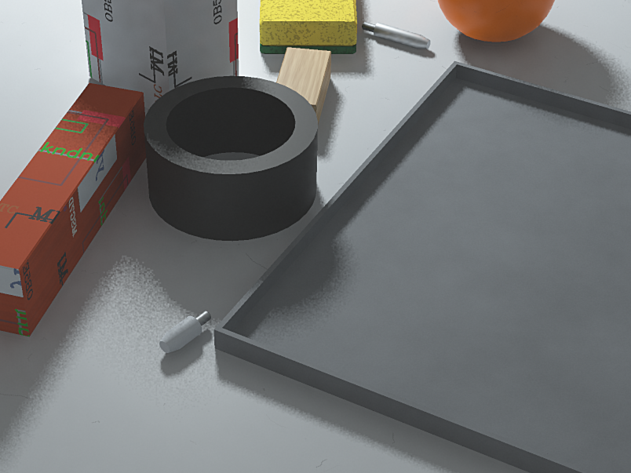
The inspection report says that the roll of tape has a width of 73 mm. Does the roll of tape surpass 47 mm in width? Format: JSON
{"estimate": true}
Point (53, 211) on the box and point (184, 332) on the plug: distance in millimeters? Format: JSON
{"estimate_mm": 73}
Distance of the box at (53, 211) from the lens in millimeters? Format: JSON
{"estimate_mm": 578}
